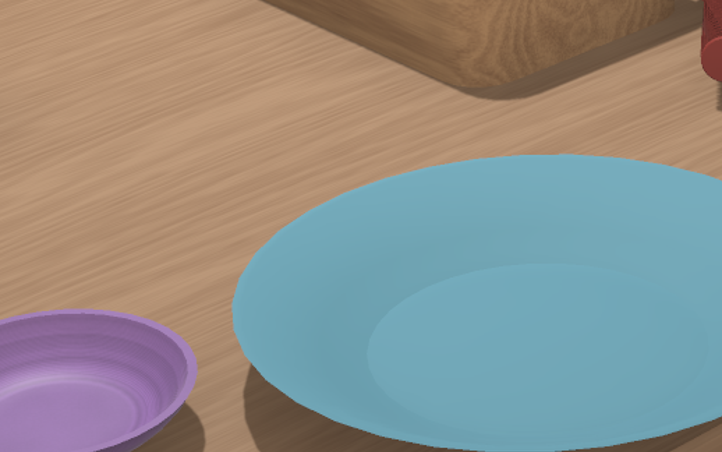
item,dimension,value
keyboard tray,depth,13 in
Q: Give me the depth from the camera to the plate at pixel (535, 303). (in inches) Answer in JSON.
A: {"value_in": 36.3}
